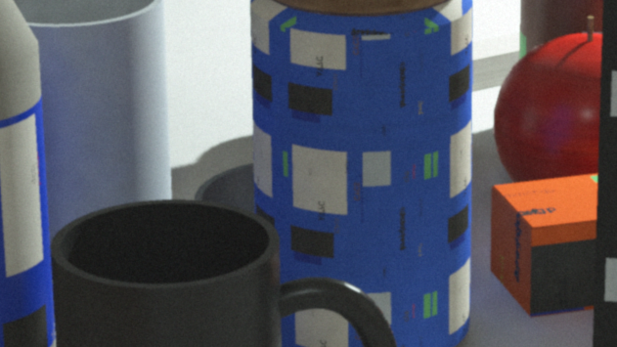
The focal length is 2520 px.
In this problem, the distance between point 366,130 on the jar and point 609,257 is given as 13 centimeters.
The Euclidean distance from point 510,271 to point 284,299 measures 29 centimeters.
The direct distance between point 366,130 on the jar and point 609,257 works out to 13 centimeters.
